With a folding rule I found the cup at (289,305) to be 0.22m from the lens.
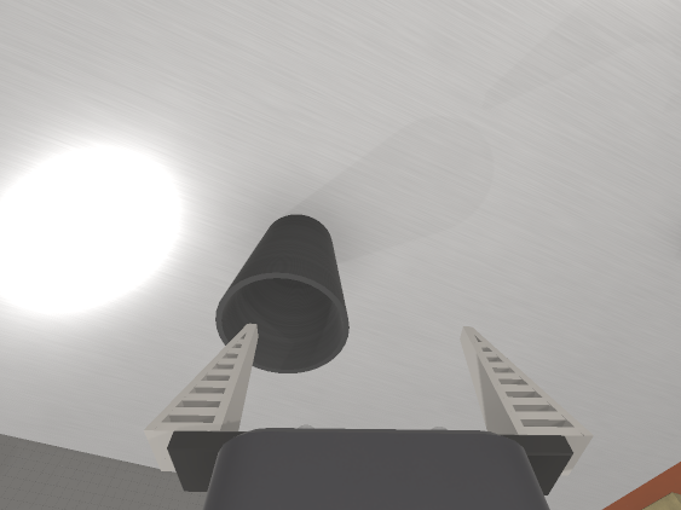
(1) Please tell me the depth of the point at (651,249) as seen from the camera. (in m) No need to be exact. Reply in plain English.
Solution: The depth is 0.24m.
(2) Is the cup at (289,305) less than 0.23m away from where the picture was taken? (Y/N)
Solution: Y.
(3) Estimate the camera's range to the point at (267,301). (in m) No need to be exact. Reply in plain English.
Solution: The camera is 0.21m from the point at (267,301).
